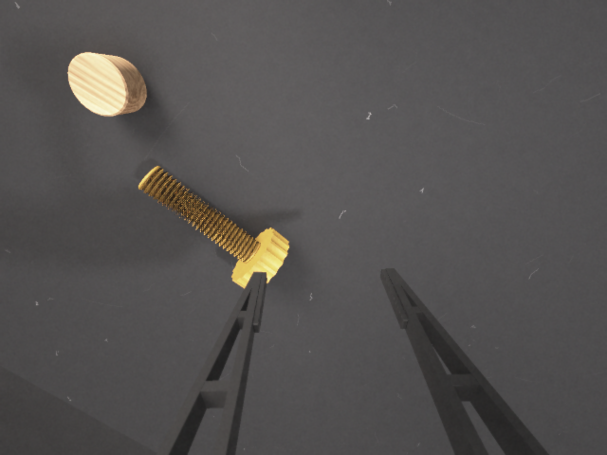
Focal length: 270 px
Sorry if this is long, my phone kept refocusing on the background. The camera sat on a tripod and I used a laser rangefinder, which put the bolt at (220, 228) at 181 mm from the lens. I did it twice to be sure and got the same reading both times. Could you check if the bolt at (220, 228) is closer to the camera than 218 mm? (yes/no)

yes

